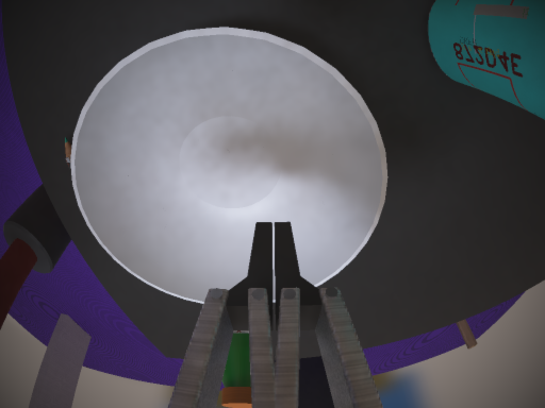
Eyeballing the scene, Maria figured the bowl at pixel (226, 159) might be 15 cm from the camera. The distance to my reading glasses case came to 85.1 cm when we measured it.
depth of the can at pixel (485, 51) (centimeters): 7.7
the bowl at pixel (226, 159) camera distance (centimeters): 17
